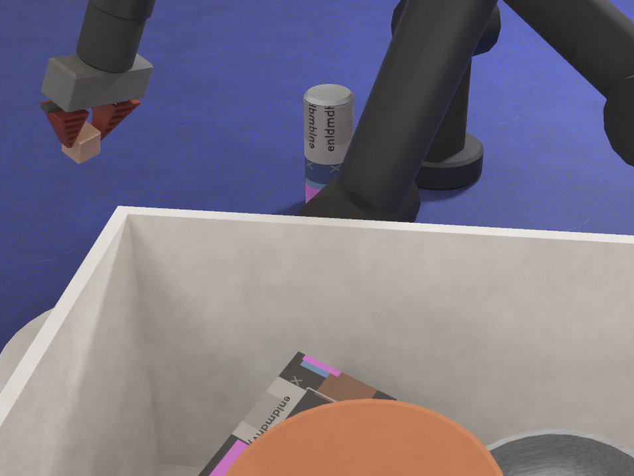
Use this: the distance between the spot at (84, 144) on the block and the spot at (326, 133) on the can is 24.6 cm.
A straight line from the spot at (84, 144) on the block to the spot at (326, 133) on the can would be 24.6 cm long.
